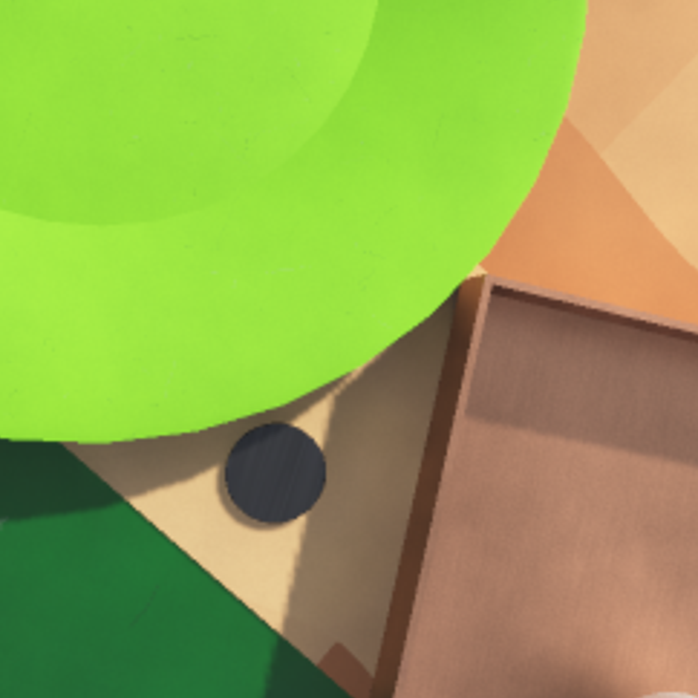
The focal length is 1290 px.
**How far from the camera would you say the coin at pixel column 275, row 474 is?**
Approx. 0.325 meters

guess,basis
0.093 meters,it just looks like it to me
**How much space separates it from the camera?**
Approx. 0.325 meters

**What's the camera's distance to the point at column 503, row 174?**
Approx. 0.316 meters

